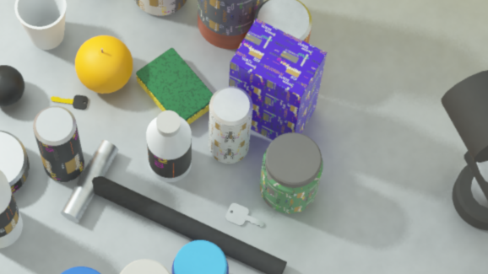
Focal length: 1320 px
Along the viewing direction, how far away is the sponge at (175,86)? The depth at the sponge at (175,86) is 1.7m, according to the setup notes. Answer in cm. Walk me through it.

Distance = 170.0 cm (your figure)
Answer: 170.0 cm
